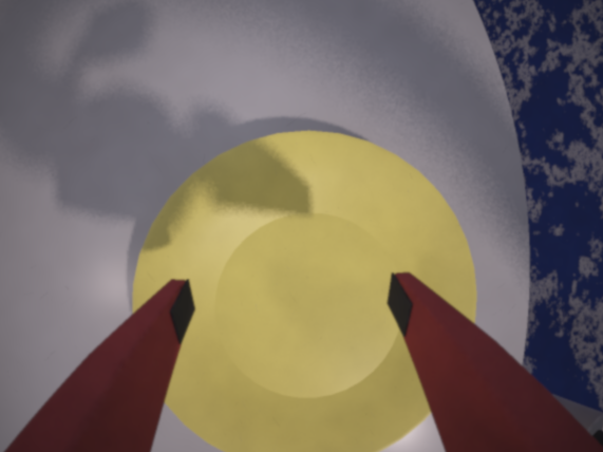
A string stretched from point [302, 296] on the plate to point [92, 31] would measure 11 in.
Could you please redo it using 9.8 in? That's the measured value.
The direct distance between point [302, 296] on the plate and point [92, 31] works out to 9.8 in.
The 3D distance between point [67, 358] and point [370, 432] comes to 7.2 in.
